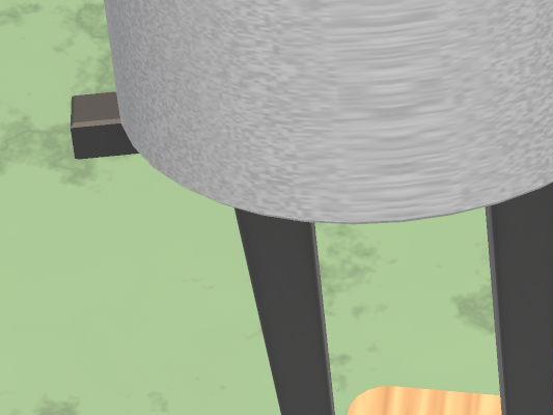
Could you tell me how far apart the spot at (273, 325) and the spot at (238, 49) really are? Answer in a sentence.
The straight-line distance between the spot at (273, 325) and the spot at (238, 49) is 62 mm.
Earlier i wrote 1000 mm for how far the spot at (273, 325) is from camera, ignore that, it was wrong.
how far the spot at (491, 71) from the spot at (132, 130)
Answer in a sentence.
A string stretched from the spot at (491, 71) to the spot at (132, 130) would measure 56 mm.
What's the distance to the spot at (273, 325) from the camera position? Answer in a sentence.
In camera coordinates, the spot at (273, 325) has a depth of 523 mm.
